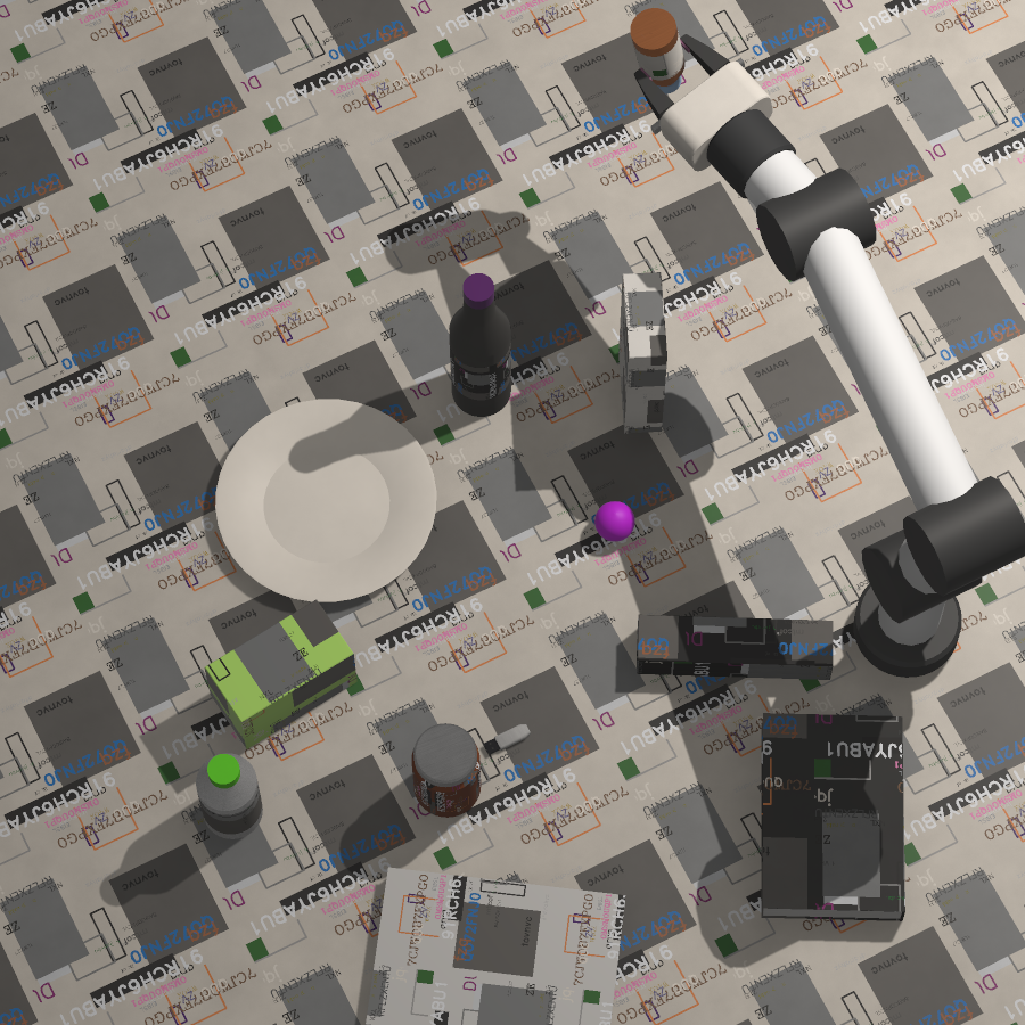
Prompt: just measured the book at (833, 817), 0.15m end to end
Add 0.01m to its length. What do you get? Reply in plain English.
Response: Going by the figure you gave, it's 0.16m.

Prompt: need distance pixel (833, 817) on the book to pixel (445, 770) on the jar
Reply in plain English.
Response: Going straight from pixel (833, 817) on the book to pixel (445, 770) on the jar covers 0.28m.

